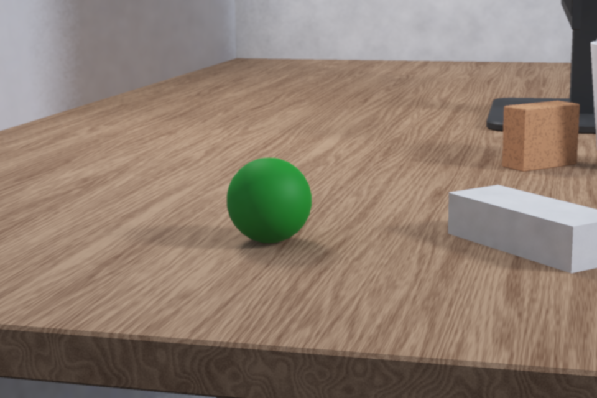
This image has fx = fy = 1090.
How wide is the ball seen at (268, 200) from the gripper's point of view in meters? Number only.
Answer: 0.055
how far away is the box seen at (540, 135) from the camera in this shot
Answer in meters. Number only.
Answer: 0.959
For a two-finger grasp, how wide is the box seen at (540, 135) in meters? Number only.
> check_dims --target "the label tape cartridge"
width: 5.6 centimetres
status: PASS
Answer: 0.07
